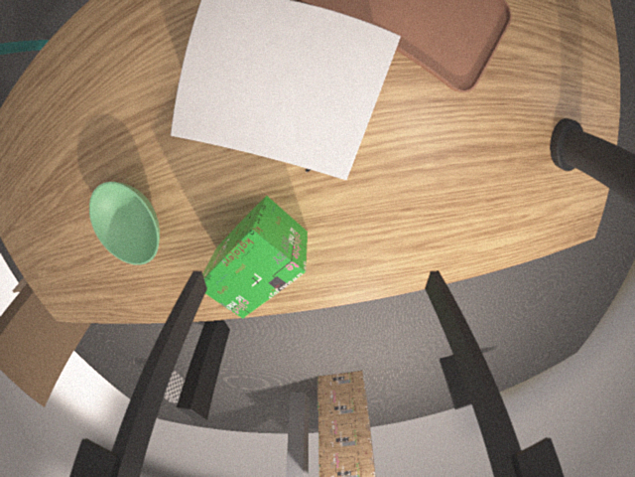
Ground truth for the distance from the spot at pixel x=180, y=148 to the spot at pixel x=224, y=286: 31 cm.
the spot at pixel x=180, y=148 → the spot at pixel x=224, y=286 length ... 31 cm
